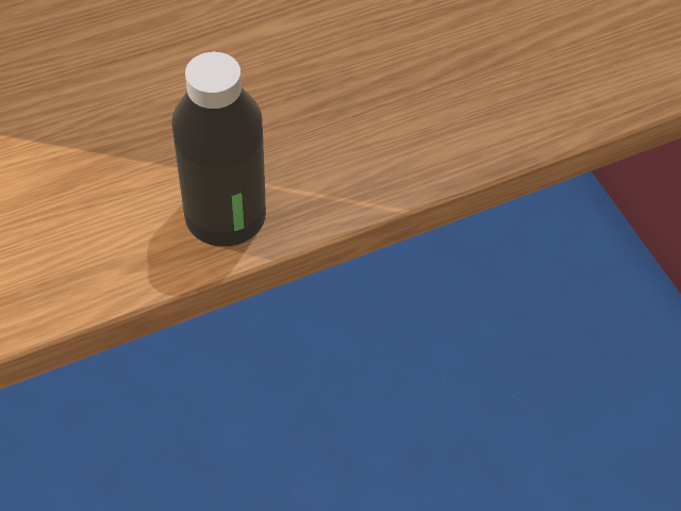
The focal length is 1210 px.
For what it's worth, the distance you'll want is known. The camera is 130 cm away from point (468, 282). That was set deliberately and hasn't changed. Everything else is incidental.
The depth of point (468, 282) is 130 cm.
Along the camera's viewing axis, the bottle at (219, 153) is 56 cm out.
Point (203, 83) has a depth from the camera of 54 cm.
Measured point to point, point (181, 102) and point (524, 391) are 74 cm apart.
